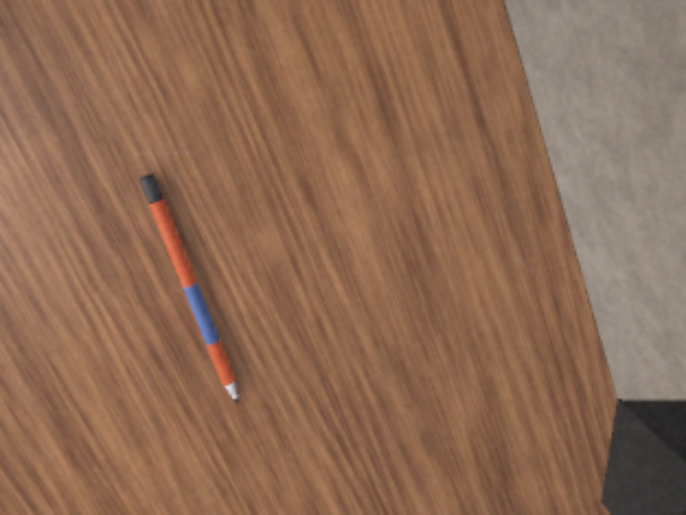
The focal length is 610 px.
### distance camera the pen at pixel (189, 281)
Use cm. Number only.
33.3

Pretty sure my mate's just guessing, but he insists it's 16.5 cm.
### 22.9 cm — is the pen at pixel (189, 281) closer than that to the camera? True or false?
false

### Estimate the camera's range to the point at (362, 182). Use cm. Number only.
33.8

